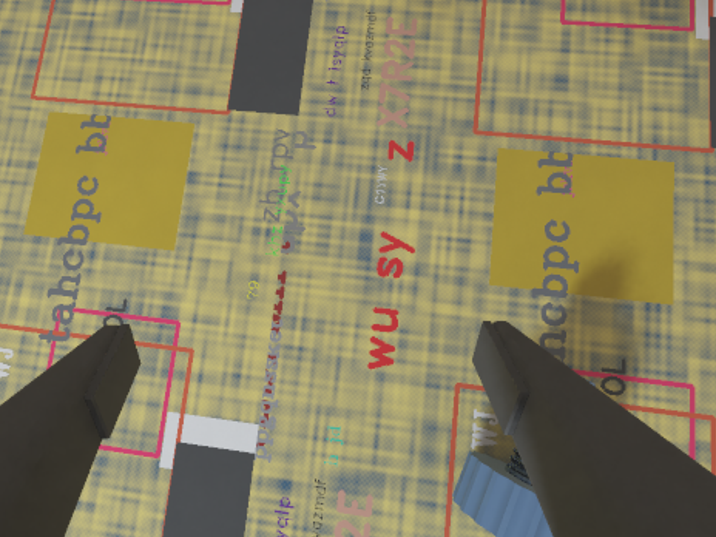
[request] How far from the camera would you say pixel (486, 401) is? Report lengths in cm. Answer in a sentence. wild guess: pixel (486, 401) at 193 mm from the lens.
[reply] Pixel (486, 401) has a depth from the camera of 21.4 centimetres.
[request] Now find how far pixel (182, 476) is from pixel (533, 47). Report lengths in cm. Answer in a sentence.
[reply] A string stretched from pixel (533, 47) to pixel (182, 476) would measure 27.4 centimetres.
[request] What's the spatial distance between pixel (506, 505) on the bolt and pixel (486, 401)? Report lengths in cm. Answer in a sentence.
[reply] In the real scene, pixel (506, 505) on the bolt and pixel (486, 401) are separated by 5.3 centimetres, point to point.
